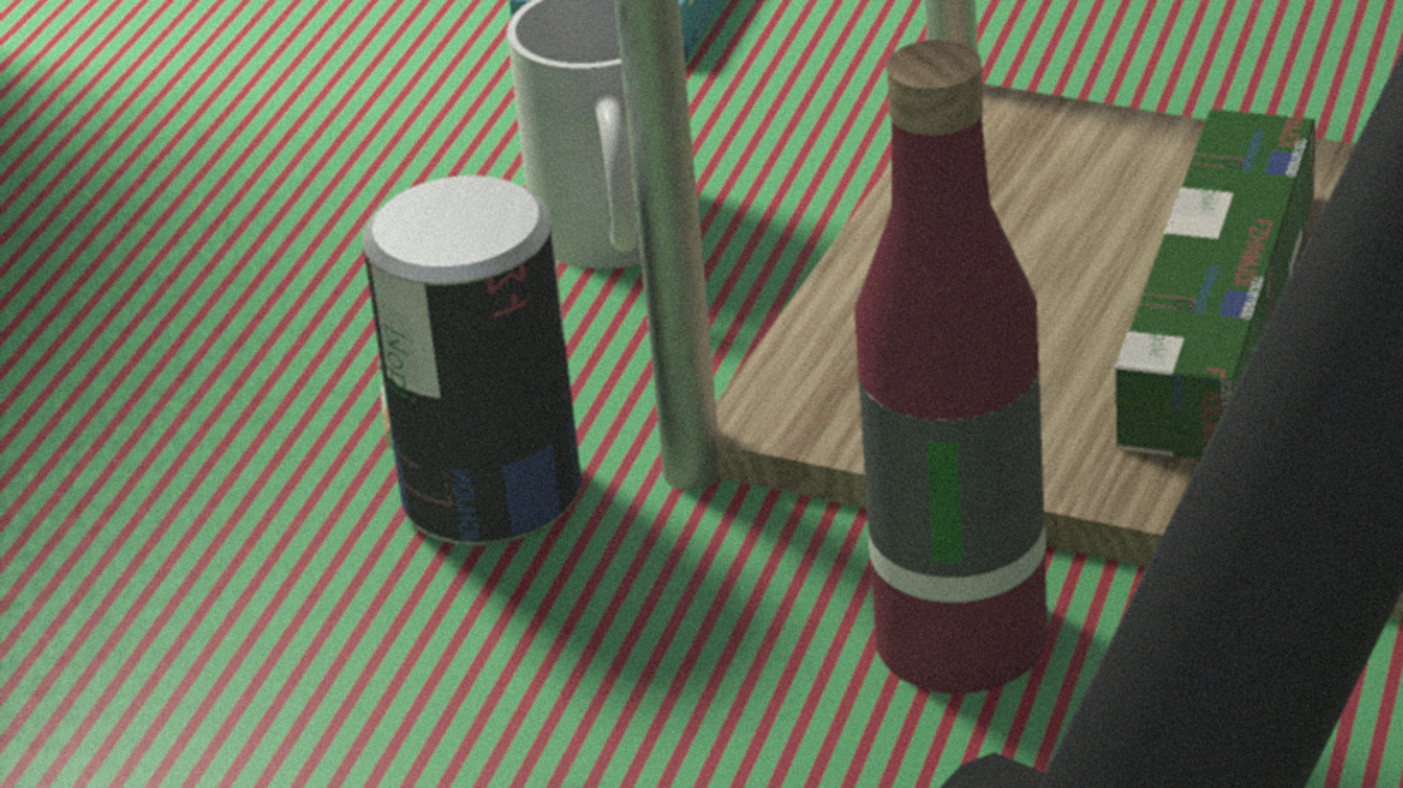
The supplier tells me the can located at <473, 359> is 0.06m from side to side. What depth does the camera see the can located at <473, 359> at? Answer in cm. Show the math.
Real size ≈ 6.0 cm (from the question)
Edge pixels: (382, 373), (566, 347)
Size in the image = sqrt((566 - 382)^2 + (373 - 347)^2) = 186 px
Focal length ≈ 3380 px
Depth = focal length * real size / size in the image = 3380 * 6.0 / 186 = 109.0 cm
